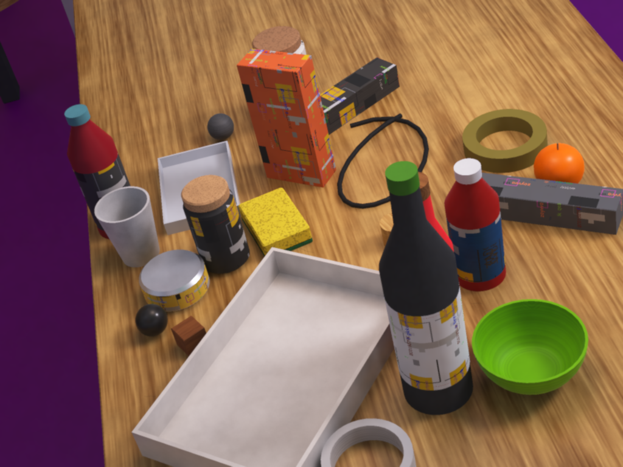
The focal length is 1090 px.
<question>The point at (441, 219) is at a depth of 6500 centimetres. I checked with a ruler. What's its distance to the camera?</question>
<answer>About 139.9 centimetres, going by the photo. Is 6500 centimetres a typo?</answer>
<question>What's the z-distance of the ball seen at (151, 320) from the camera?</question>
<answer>130.9 centimetres</answer>
